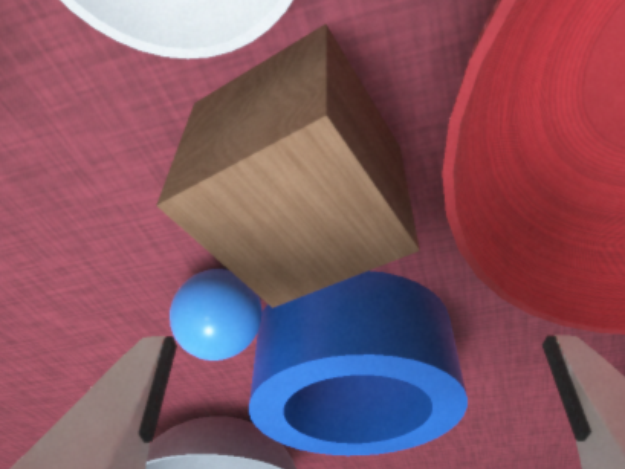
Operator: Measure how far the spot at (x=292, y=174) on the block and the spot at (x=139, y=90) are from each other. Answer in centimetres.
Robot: 8.1 centimeters
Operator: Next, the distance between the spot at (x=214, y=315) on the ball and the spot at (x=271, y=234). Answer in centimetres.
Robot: 8.2 centimeters
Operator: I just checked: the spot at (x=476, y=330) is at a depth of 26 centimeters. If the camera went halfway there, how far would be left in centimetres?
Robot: 13 centimeters
